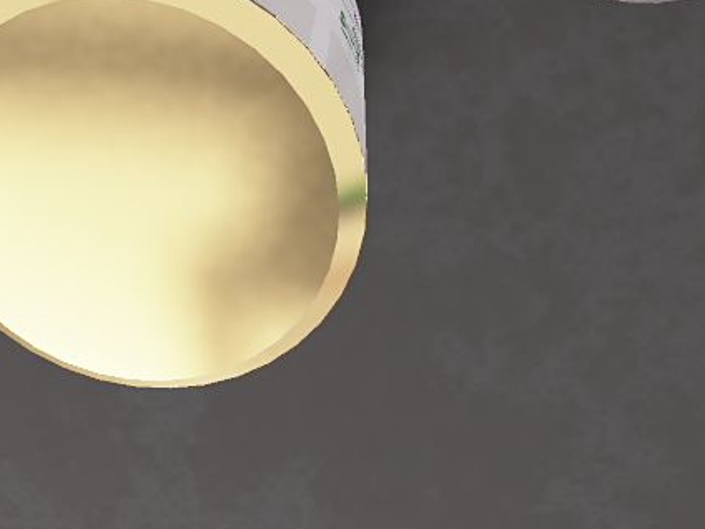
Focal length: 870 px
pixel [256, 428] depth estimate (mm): 291
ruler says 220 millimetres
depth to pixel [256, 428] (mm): 220
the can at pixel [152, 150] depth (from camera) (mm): 93
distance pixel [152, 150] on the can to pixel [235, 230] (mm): 12
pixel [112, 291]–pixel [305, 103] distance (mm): 31
